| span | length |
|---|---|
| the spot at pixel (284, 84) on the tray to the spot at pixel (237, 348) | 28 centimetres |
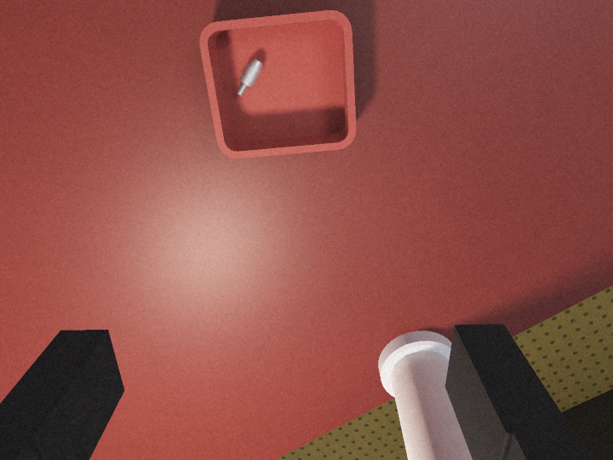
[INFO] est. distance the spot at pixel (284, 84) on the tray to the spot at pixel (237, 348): 28 centimetres
